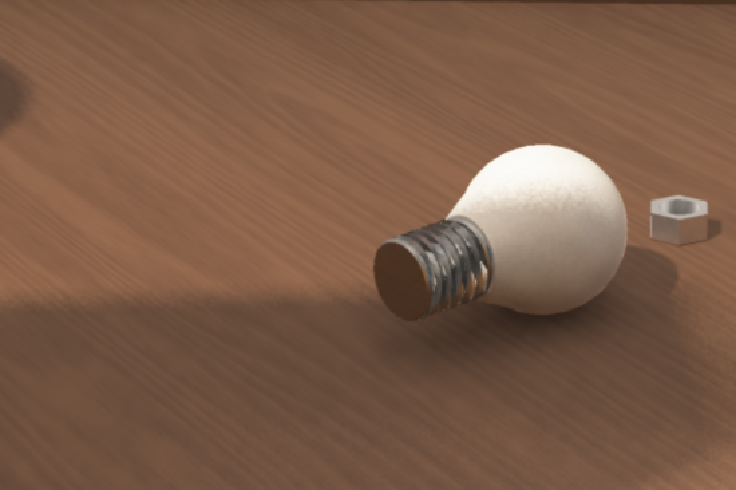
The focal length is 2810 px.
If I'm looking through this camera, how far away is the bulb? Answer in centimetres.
44.4 centimeters from the camera.
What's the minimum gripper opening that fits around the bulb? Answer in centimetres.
Maybe 2.4 centimeters.
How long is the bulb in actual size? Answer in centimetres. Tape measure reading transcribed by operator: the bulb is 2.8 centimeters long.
2.8 centimeters end to end.
